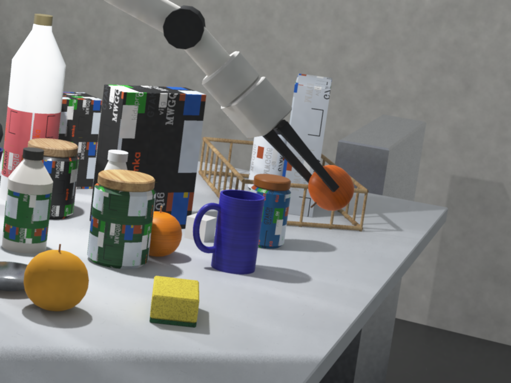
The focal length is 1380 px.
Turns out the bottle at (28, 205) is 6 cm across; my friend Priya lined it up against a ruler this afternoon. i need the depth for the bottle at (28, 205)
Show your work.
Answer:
True size ≈ 6.0 cm (given)
Edges: (6, 198), (51, 202)
Size in pixels = √((51 − 6)² + (202 − 198)²) = 45 px
Depth = focal length × true size / size in pixels = 1380 × 6.0 / 45 = 184.0 cm
